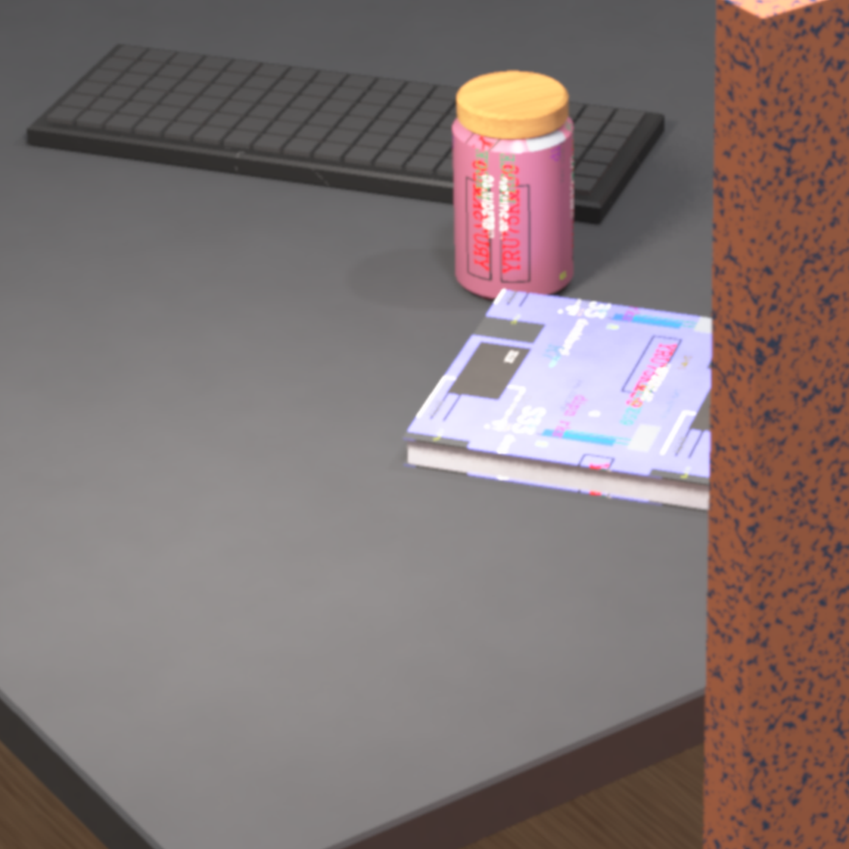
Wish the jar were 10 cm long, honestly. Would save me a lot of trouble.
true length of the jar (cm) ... 12
